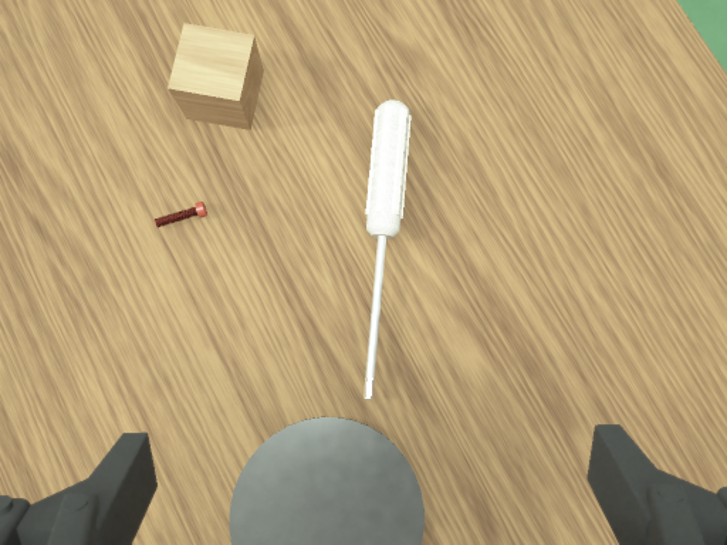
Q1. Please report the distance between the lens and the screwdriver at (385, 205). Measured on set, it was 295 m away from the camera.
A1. Roughly 295 millimeters. The 295 m figure must have the wrong number or unit.

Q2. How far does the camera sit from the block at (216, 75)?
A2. 286 millimeters

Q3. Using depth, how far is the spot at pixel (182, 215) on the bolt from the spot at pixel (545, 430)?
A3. 207 millimeters

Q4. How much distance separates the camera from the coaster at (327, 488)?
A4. 284 millimeters

